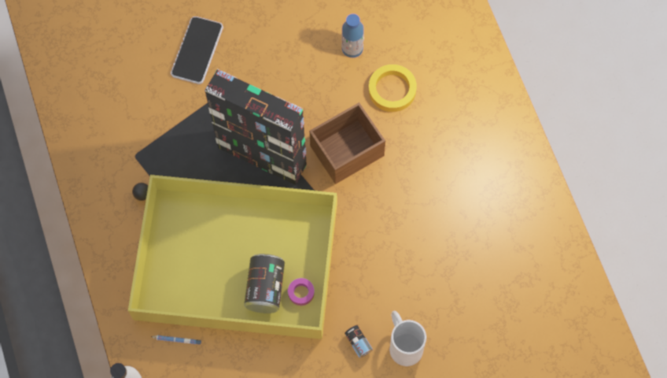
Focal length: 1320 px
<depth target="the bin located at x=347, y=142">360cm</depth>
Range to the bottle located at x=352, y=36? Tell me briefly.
Depth: 358cm.
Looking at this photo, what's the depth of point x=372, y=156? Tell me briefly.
353cm.
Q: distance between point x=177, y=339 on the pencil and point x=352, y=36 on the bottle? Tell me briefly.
I get 94cm.
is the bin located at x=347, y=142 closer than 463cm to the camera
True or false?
True
